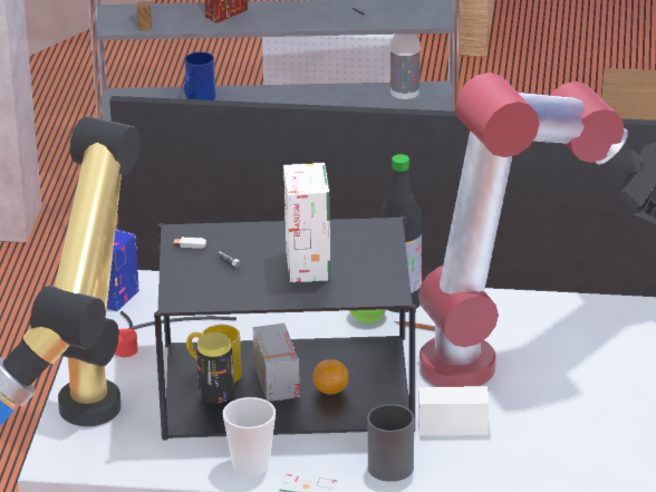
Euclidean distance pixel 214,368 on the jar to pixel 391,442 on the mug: 0.36 metres.
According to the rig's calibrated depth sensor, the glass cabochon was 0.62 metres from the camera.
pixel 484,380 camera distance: 4.41 metres.
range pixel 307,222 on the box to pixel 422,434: 0.42 metres.
